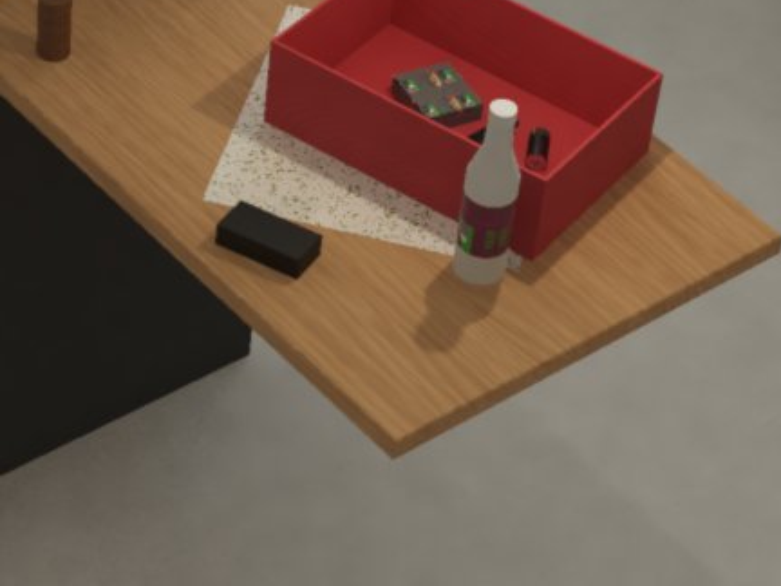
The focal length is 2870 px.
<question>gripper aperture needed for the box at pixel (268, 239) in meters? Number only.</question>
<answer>0.05</answer>
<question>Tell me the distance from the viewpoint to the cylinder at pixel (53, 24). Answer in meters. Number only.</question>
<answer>3.39</answer>
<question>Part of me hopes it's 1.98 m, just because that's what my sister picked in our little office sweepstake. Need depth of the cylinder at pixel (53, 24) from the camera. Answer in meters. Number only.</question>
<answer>3.39</answer>
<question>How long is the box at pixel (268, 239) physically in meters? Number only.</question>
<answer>0.11</answer>
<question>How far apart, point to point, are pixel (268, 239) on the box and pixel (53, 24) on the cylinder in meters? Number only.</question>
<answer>0.42</answer>
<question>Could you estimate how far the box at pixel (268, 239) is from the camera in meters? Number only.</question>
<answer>3.18</answer>
